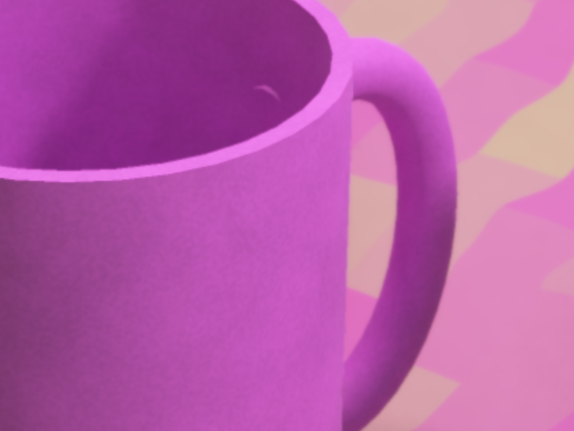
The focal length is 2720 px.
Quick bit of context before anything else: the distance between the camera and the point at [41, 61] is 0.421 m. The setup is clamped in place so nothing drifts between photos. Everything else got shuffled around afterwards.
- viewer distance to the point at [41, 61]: 0.421 m
